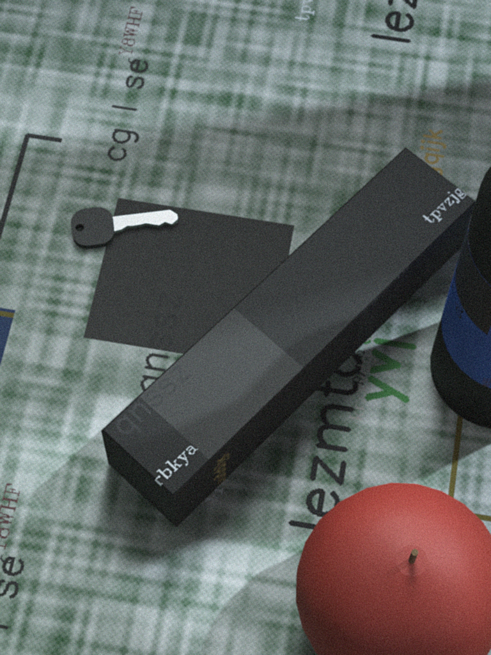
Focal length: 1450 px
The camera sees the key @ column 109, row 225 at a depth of 67.1 cm.
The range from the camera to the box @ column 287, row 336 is 60.6 cm.
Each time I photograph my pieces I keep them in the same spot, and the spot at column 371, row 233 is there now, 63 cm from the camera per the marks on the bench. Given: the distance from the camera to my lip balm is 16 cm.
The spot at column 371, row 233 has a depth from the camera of 63 cm.
